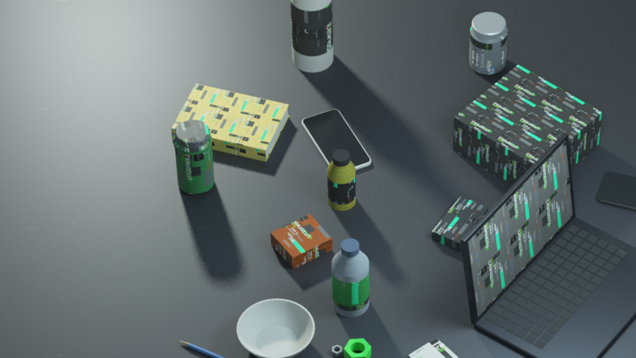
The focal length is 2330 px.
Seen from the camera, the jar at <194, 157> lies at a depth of 400 centimetres.
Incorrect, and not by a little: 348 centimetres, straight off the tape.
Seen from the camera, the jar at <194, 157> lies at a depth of 348 centimetres.
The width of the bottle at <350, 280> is 5 centimetres.
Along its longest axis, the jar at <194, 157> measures 12 centimetres.
